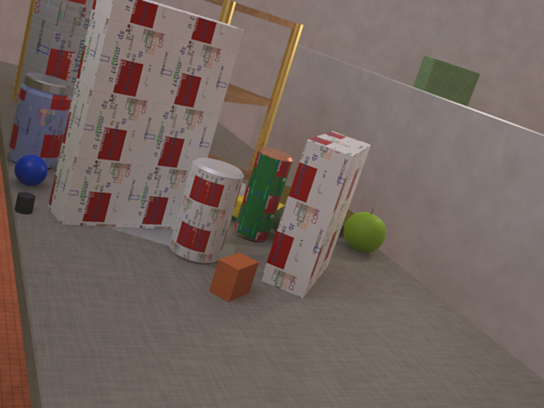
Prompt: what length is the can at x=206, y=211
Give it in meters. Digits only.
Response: 0.131

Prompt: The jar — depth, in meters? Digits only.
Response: 0.917

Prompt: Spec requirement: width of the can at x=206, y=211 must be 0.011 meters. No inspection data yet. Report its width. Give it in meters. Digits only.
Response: 0.064

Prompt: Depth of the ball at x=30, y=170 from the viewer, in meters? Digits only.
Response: 0.853

